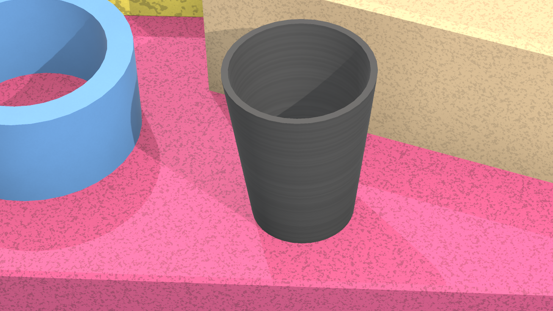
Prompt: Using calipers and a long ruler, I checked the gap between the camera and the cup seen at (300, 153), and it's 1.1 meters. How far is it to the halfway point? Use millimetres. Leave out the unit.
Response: 550

